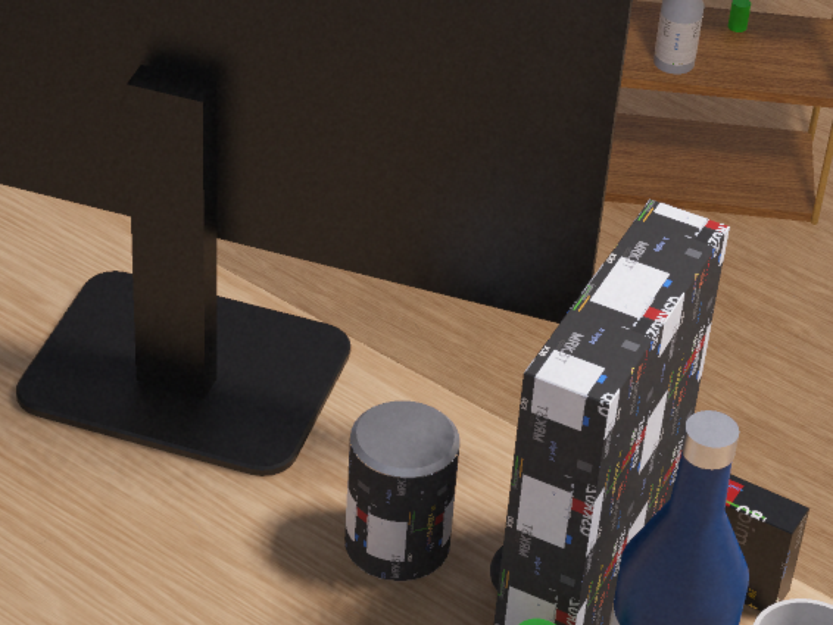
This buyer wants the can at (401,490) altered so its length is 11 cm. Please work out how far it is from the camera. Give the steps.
True size ≈ 12.4 cm
Endpoints: (391, 579), (408, 402)
Size in pixels = sqrt((408 - 391)^2 + (579 - 402)^2) = 178 px
Focal length ≈ 2310 px
Distance from the camera = focal length * true size / size in pixels = 2310 * 12.4 / 178 = 160.9 cm
